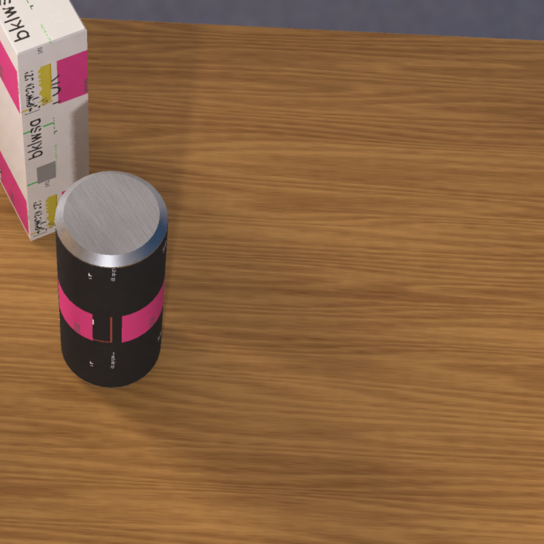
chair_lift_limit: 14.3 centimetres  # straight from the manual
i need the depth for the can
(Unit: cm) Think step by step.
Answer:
Actual span ≈ 5.1 cm
Endpoints: (58, 279), (164, 279)
Span in the image = 164 - 58 = 106 px
Focal length ≈ 1740 px
Depth = focal length × actual span / span in the image = 1740 × 5.1 / 106 = 83.7 cm
